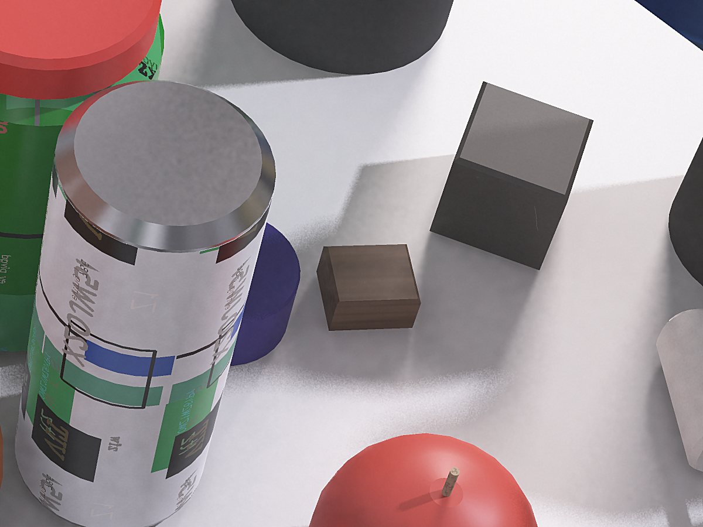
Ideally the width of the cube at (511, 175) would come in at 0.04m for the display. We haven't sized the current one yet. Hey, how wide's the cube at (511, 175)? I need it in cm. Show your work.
Depth ~ 71.0 cm
Endpoints: (455, 155), (568, 196)
Size in pixels = sqrt((568 - 455)**2 + (196 - 155)**2) = 120 px
Focal length ~ 2370 px
Physical size = depth * size in pixels / focal length = 71.0 * 120 / 2370 = 3.6 cm
